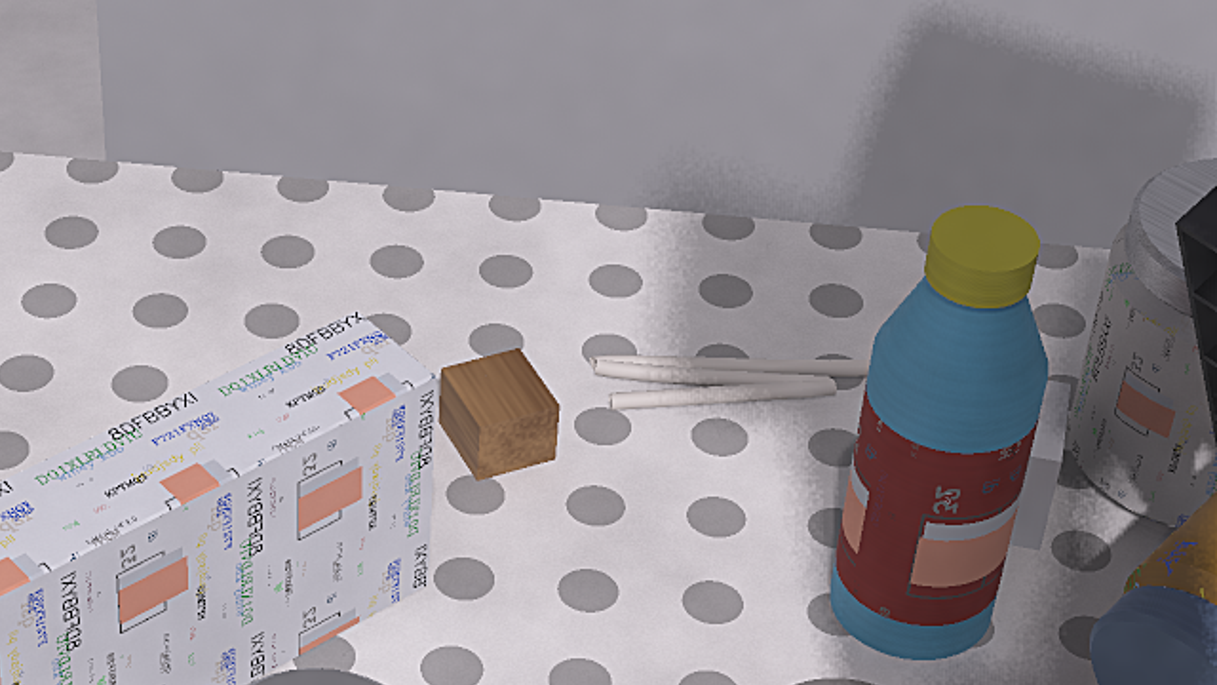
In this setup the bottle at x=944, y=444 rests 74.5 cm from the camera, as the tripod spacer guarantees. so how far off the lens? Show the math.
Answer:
Depth ≈ 74.5 cm (given)
There's nothing to calculate: the depth is 74.5 cm.
